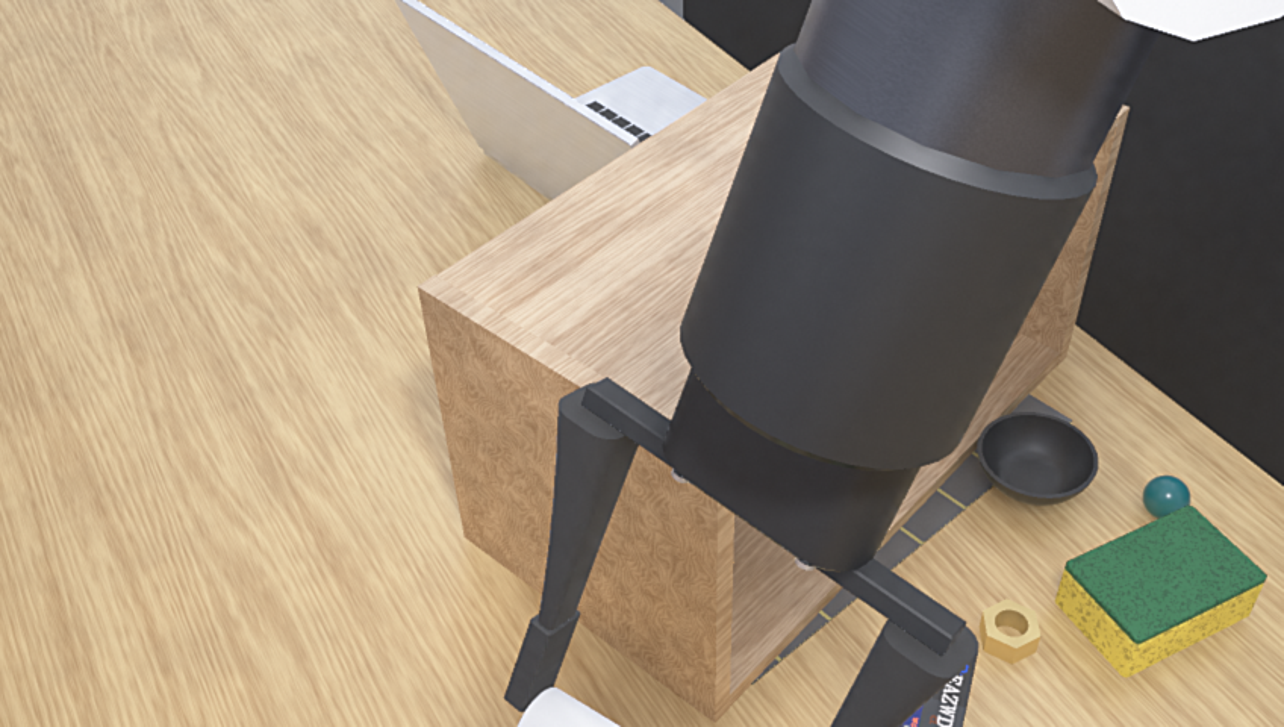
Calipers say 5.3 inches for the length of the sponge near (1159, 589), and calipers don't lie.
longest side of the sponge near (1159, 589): 5.3 inches
